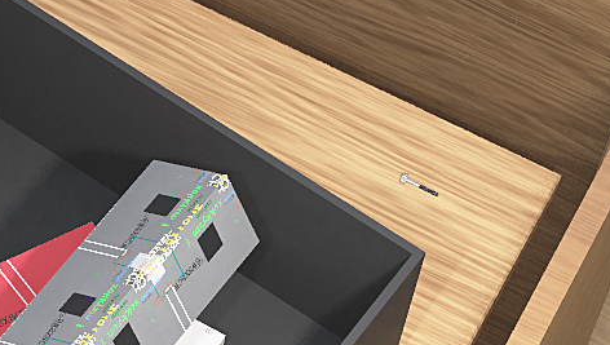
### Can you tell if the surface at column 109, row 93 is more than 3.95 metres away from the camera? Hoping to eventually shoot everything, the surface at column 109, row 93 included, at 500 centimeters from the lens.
No.

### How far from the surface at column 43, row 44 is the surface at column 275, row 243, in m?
0.24

